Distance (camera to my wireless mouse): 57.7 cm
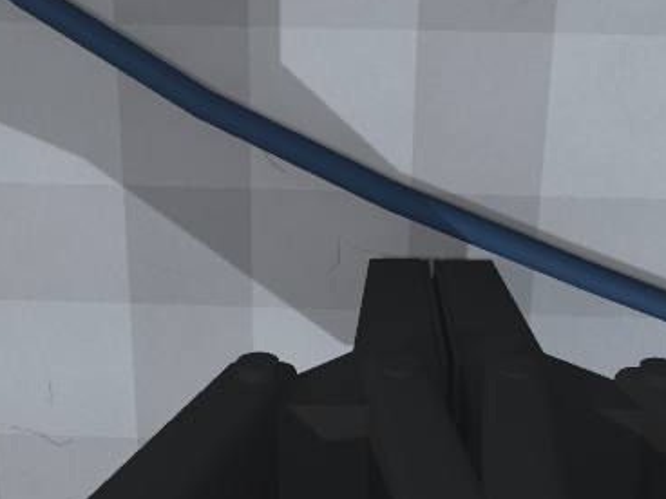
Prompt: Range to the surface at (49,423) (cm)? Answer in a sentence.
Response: The camera sees the surface at (49,423) at a depth of 15.8 cm.

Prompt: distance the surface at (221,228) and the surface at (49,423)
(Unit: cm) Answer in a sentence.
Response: From the surface at (221,228) to the surface at (49,423) it is 4.6 cm.

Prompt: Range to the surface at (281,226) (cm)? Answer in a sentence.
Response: In camera coordinates, the surface at (281,226) has a depth of 14.5 cm.

